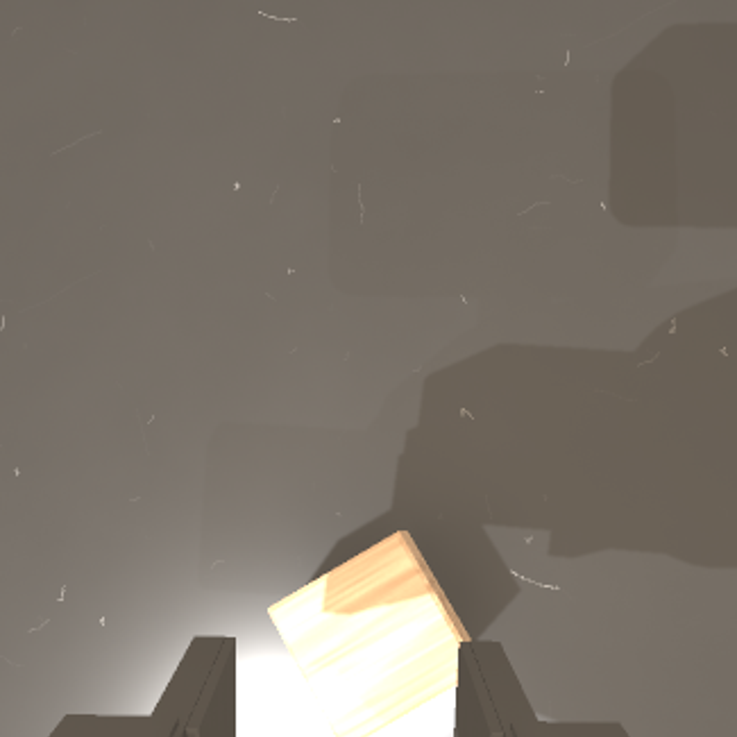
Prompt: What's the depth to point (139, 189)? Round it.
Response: 24 cm

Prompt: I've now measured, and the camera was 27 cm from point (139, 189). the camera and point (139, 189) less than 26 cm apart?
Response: Nope

